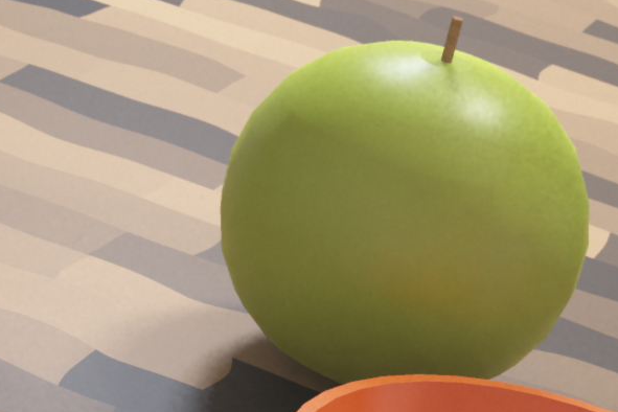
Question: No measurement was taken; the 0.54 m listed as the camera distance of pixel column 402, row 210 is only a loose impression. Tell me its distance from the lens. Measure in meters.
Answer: Approx. 0.589 m.

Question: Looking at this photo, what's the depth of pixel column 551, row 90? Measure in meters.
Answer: Approx. 0.874 m.

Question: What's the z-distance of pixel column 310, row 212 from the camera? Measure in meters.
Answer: Approx. 0.595 m.

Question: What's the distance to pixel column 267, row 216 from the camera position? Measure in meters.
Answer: Approx. 0.603 m.

